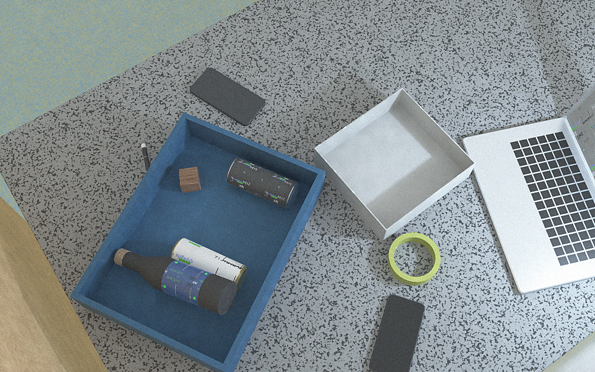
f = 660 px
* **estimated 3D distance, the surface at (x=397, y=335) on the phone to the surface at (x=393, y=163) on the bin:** 341 millimetres
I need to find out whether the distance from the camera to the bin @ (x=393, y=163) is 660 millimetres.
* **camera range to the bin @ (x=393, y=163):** 1306 millimetres
